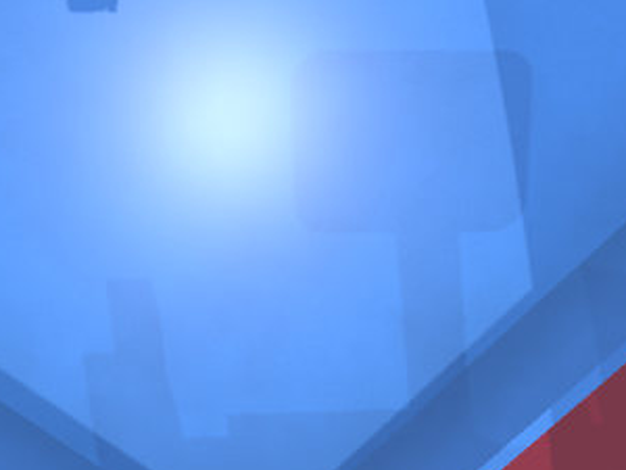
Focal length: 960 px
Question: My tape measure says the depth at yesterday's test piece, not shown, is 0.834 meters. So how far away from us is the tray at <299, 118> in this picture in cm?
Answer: 24.5 centimetres

